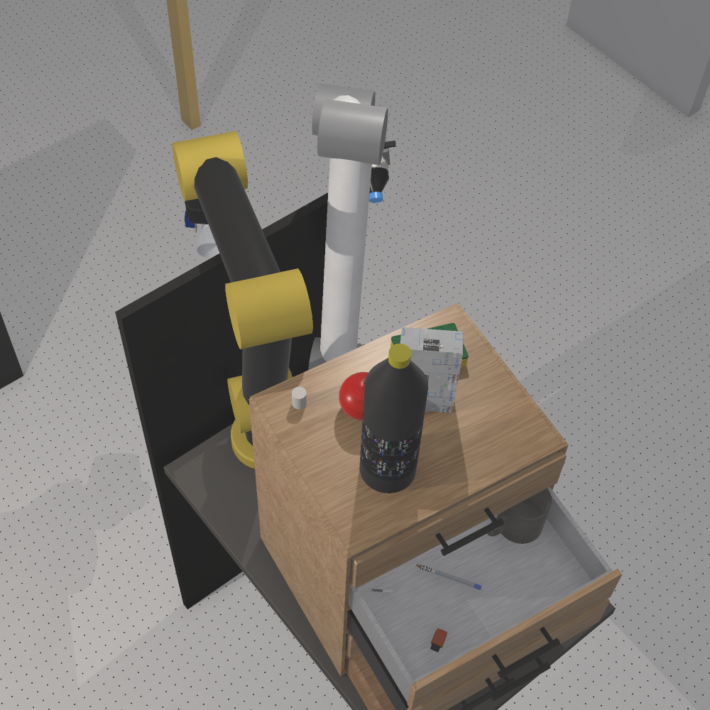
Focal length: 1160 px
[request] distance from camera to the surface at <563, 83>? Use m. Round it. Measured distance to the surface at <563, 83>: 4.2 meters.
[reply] 4.2
